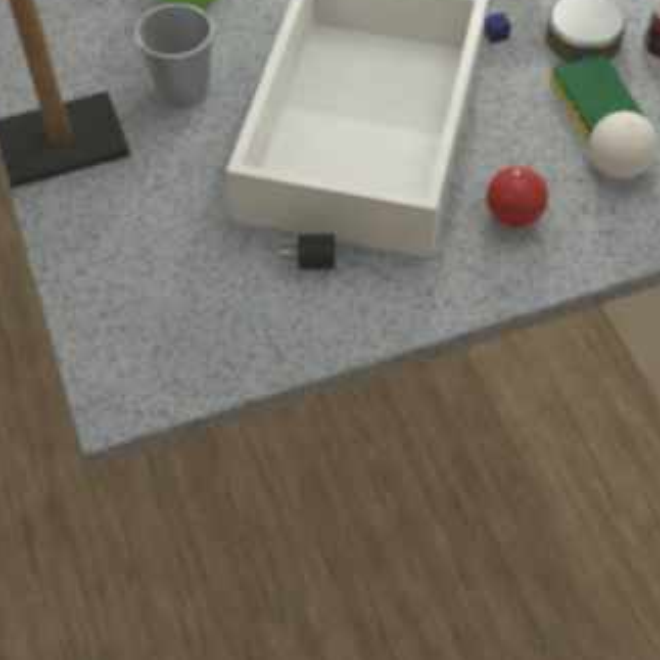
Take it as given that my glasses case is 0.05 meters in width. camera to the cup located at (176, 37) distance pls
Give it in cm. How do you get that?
Actual size ≈ 6.8 cm
Edges: (144, 56), (211, 56)
Size in pixels = 211 - 144 = 67 px
Focal length ≈ 1180 px
Depth = focal length × actual size / size in pixels = 1180 × 6.8 / 67 = 119.8 cm
